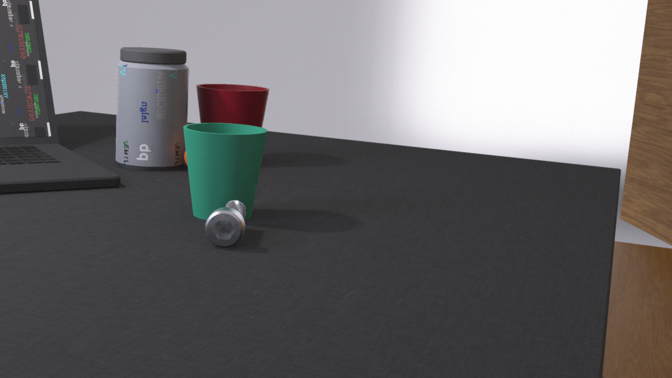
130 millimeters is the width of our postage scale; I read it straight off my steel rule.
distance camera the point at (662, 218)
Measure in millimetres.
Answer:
5007 millimeters
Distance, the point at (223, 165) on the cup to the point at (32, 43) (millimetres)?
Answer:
467 millimeters
